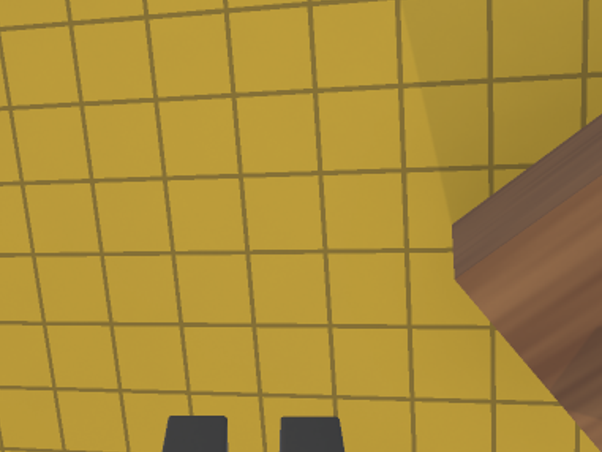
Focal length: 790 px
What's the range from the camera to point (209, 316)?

198 mm

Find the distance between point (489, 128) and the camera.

174 mm

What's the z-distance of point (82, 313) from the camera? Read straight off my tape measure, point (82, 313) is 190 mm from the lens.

190 mm

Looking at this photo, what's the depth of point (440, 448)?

184 mm

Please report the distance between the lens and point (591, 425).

140 mm

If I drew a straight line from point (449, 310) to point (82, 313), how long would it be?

86 mm

